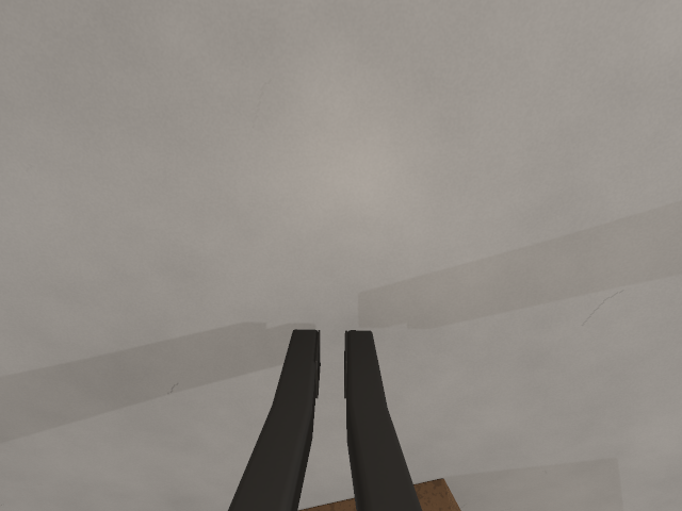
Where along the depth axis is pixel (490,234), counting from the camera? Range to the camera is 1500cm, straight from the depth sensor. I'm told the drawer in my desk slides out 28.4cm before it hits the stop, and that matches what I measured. It looks closer to 11.8cm, so I'd double-check that 1500cm.
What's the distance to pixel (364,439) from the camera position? 8.9cm
